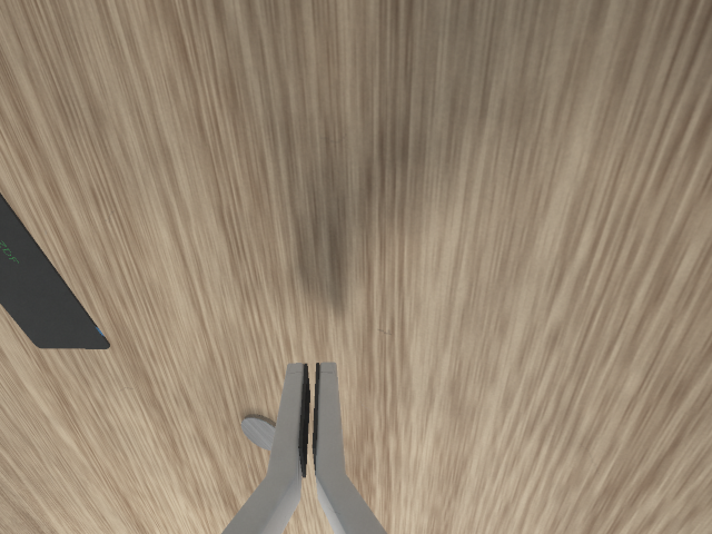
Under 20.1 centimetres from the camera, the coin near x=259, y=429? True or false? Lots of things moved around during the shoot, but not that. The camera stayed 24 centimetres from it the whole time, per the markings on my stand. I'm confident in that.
false
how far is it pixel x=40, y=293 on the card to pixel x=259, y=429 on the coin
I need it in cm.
14.1 centimetres
